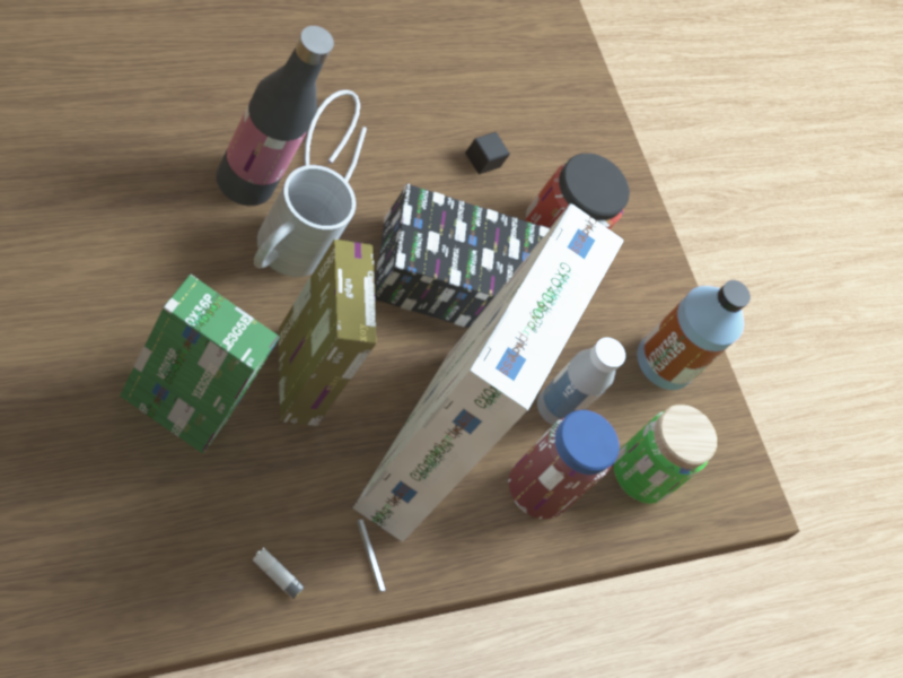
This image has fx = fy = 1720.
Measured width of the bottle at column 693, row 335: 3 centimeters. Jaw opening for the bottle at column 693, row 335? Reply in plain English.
3 centimeters, going by the figure you gave.
